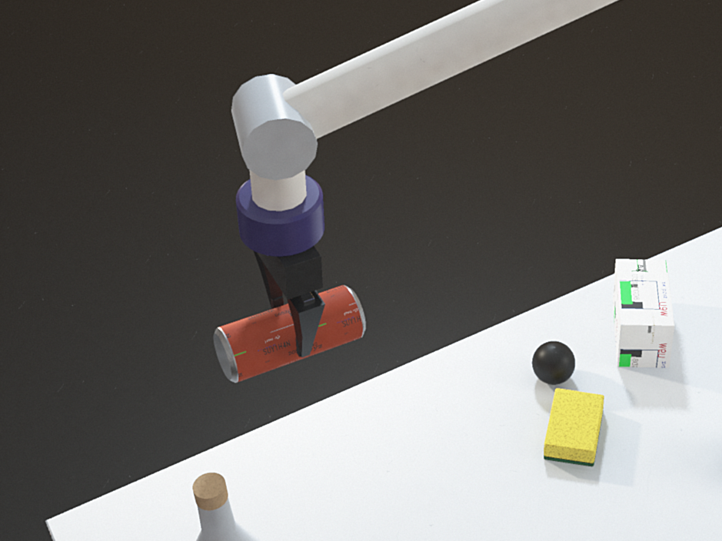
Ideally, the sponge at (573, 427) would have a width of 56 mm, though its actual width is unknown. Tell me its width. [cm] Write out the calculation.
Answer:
Distance from the camera ≈ 154.6 cm
Edge pixels: (548, 422), (599, 431)
Span in pixels = √((599 - 548)² + (431 - 422)²) = 52 px
Focal length ≈ 1260 px
True span = distance from the camera × span in pixels / focal length = 154.6 × 52 / 1260 = 6.4 cm
